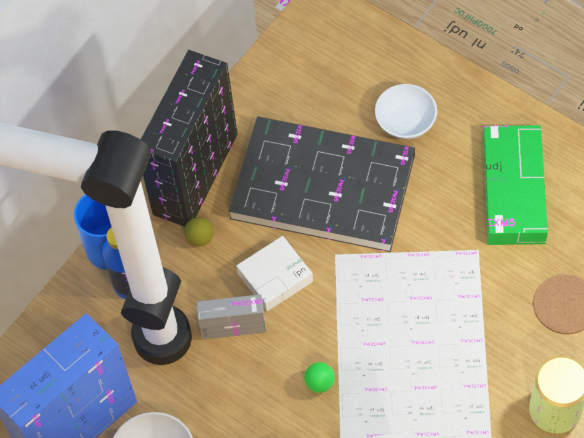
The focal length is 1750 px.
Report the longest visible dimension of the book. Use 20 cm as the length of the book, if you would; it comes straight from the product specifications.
It's 20 cm long.
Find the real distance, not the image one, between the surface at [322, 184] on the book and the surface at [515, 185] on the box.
It comes to 23 cm.
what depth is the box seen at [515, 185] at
That's 210 cm.
